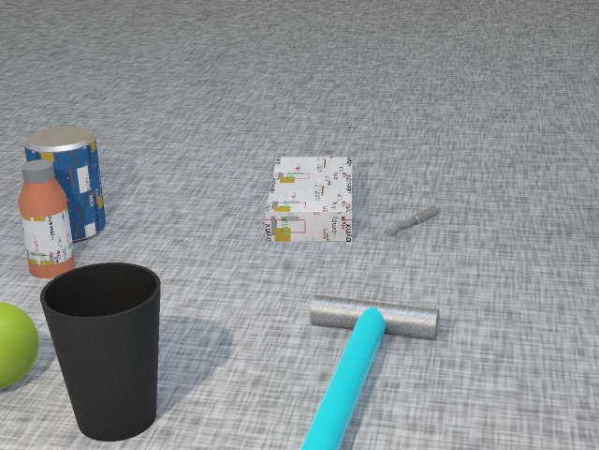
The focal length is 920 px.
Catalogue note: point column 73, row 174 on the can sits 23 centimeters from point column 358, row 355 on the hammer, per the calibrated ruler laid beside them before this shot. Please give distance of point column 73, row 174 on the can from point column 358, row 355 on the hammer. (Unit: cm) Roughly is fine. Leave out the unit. 23
